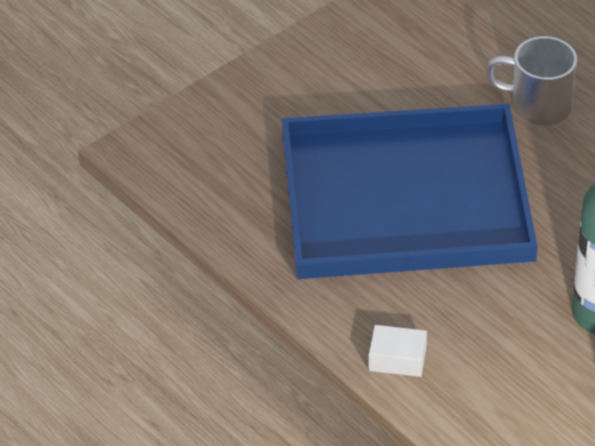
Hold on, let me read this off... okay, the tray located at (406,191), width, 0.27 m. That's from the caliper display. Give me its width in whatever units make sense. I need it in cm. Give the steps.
Physical span = 27.0 cm (as stated)
Answer: 27.0 cm
